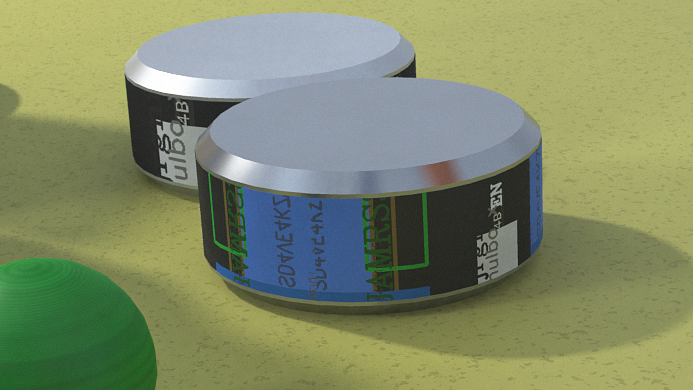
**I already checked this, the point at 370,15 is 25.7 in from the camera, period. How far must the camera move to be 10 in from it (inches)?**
That would be 15.7 in.

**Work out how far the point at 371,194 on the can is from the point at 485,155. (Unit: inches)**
1.2 in

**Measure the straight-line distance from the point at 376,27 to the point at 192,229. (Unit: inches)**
It comes to 3.7 in.

